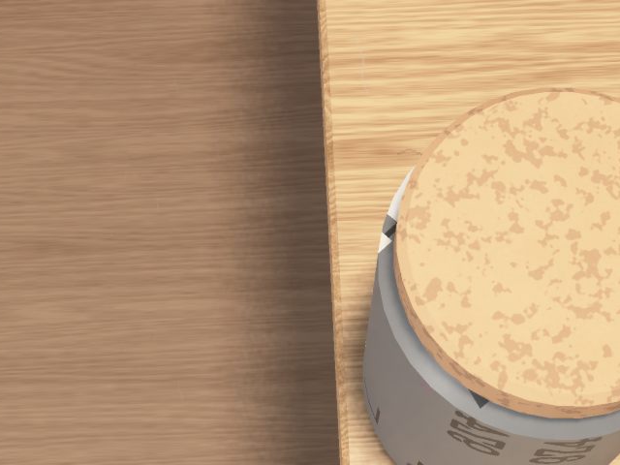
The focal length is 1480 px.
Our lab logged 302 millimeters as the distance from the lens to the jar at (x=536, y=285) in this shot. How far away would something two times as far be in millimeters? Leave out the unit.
604
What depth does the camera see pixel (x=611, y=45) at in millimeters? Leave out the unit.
458
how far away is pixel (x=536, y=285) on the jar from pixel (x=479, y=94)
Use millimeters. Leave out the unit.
159
